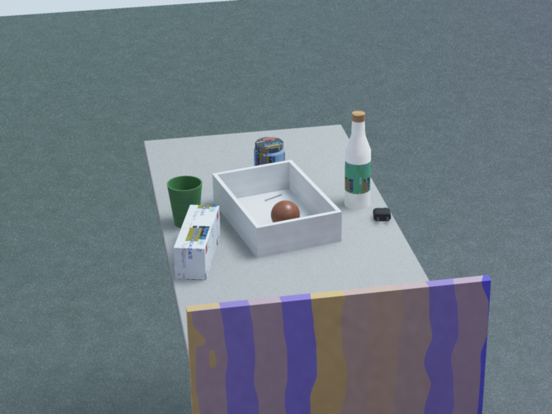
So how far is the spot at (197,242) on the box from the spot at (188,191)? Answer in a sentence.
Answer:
A straight line from the spot at (197,242) on the box to the spot at (188,191) would be 21 centimetres long.
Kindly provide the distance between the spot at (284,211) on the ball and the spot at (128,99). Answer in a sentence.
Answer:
The Euclidean distance from the spot at (284,211) on the ball to the spot at (128,99) measures 332 centimetres.
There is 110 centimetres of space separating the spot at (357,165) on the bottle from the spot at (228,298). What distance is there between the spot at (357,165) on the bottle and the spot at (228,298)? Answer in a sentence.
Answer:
As the crow flies, the spot at (357,165) on the bottle to the spot at (228,298) is 110 centimetres.
